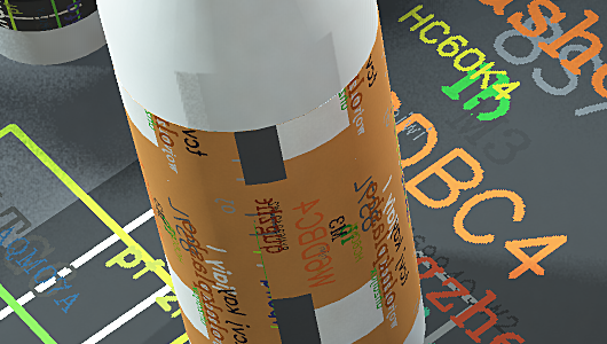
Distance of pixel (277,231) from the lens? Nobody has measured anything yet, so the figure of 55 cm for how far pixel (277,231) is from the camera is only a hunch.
Maybe 61.6 cm.
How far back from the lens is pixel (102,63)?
That's 77.7 cm.
